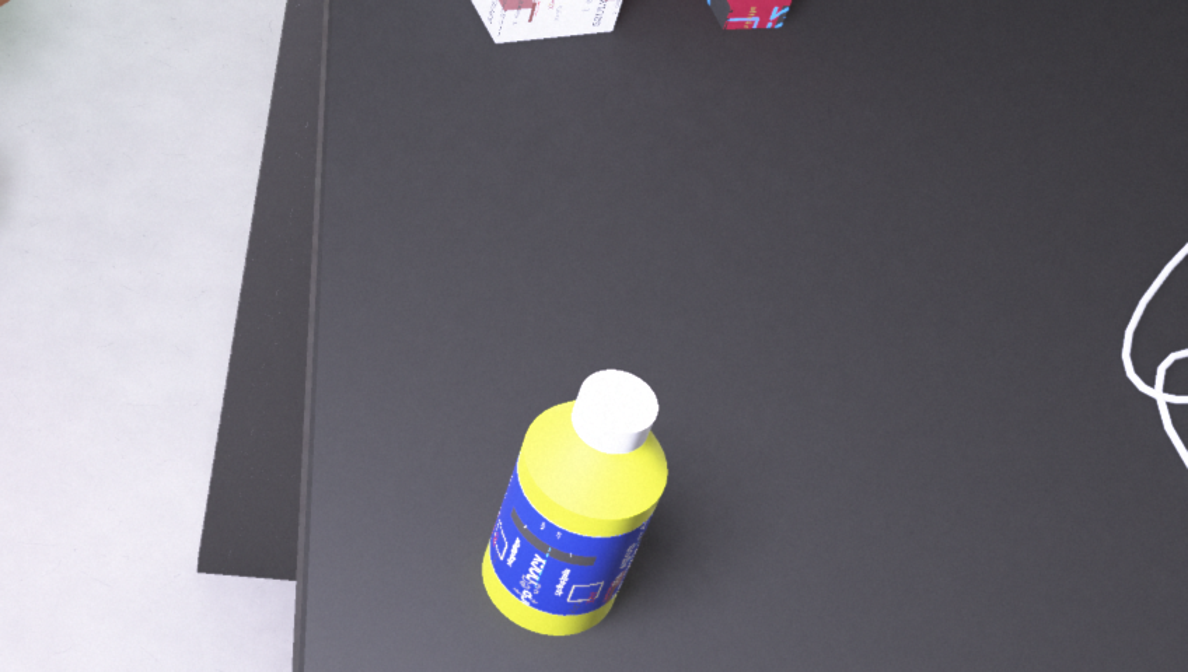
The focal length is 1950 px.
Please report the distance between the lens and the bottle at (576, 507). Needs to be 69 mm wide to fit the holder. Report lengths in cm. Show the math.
Actual size: about 5.6 cm
Edges: (513, 473), (645, 530)
Apparent size = sqrt((645 - 513)^2 + (530 - 473)^2) = 144 px
Depth = focal length * actual size / apparent size = 1950 * 5.6 / 144 = 75.8 cm
